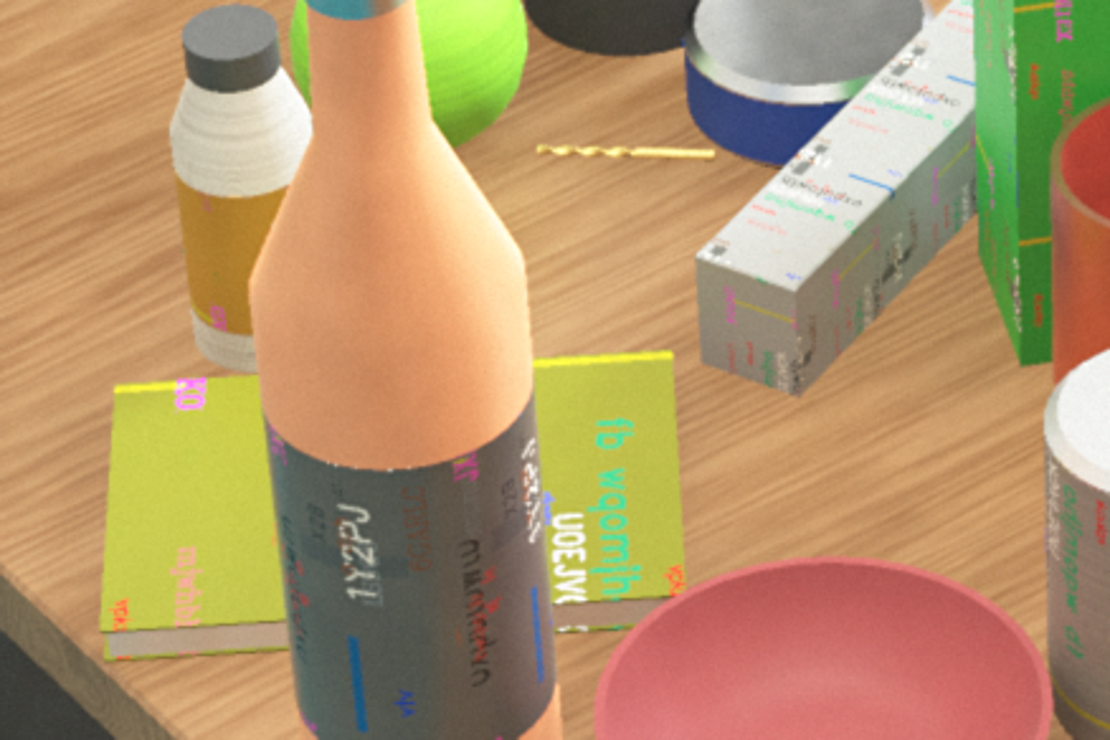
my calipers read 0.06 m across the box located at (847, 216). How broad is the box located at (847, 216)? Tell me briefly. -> 0.06 m
